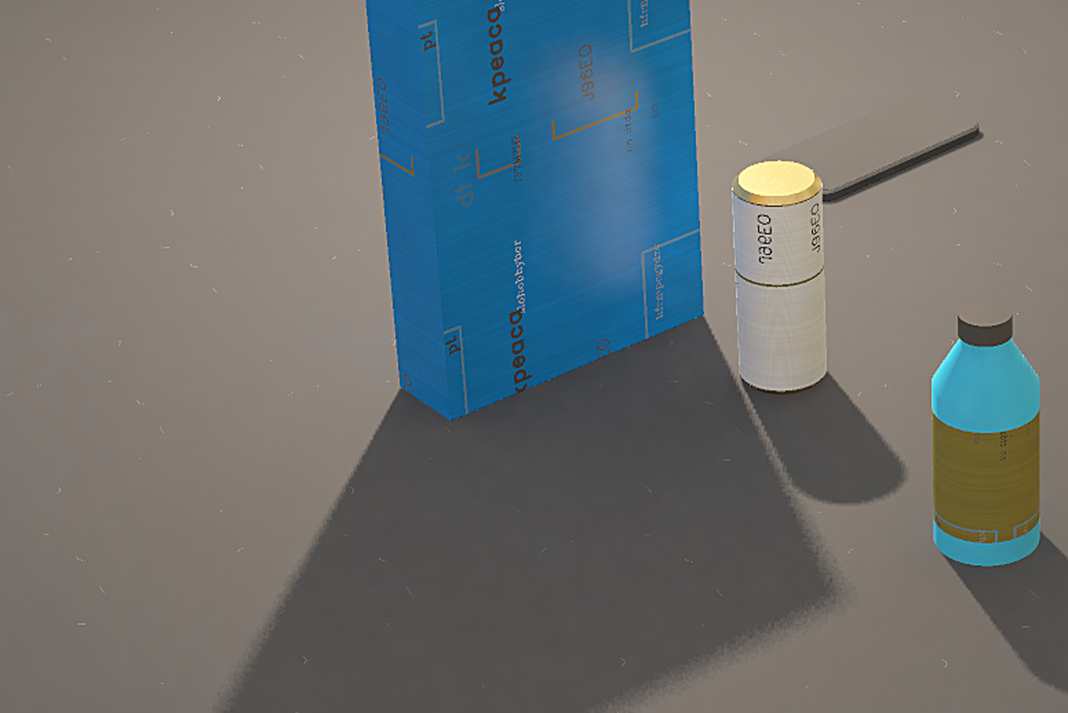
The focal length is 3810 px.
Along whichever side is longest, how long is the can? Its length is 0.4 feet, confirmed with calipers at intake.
0.4 feet
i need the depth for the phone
about 7.3 feet
